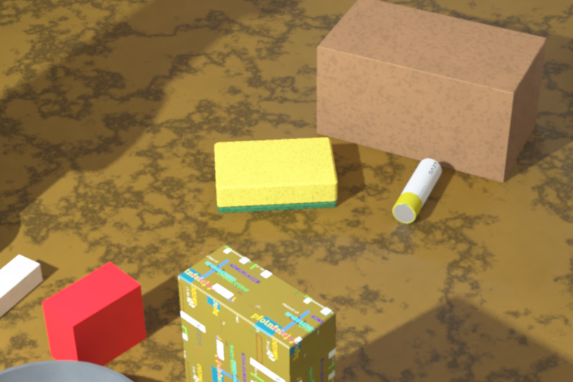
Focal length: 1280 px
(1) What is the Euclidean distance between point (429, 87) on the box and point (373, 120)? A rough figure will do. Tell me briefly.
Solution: The distance is about 0.07 meters.
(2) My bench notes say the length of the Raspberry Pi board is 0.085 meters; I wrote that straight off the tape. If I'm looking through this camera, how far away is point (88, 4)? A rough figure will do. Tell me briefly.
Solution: Approximately 1.4 meters.
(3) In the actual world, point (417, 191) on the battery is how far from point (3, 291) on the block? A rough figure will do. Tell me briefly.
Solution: Looks like 0.36 meters.
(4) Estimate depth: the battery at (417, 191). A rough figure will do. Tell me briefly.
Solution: About 1.1 meters.
